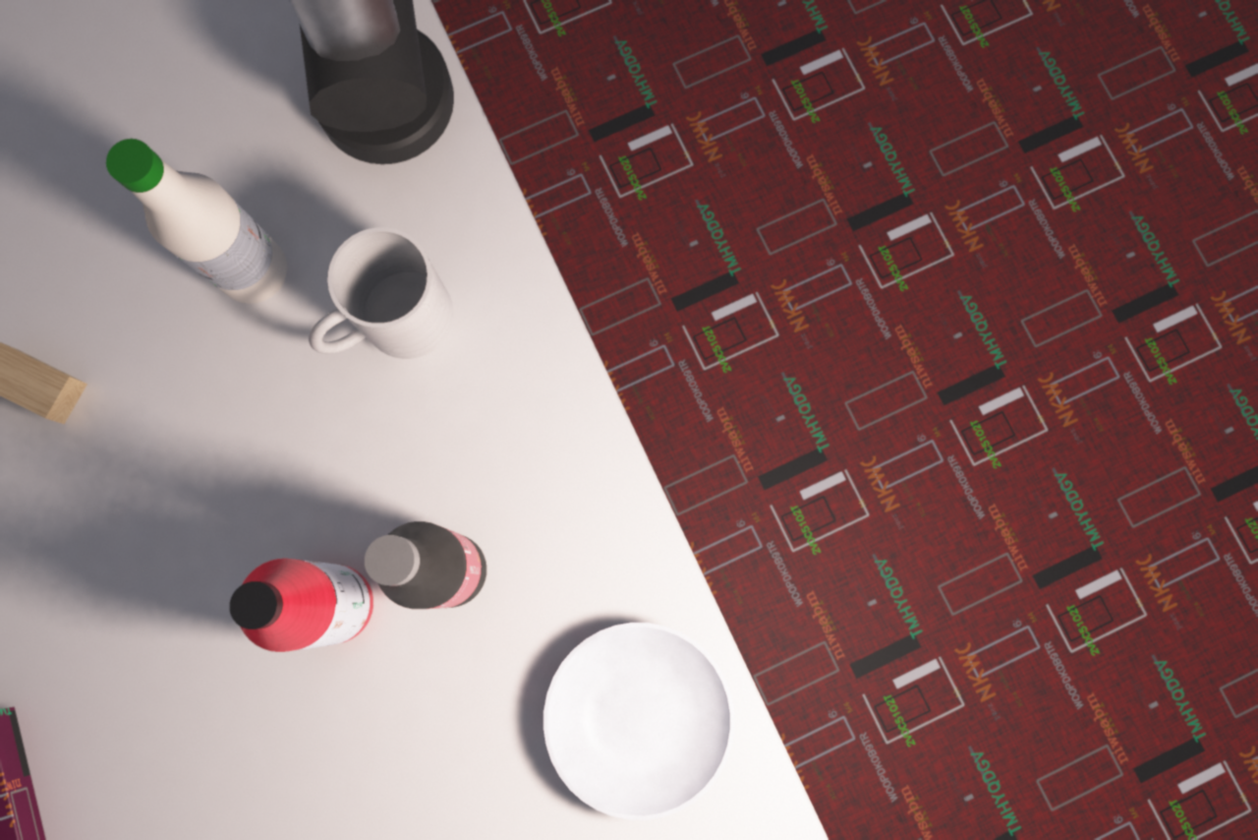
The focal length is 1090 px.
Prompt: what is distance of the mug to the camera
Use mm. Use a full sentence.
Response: The mug is at a depth of 915 millimeters.

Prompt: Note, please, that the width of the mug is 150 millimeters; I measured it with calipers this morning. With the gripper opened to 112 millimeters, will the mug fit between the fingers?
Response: no

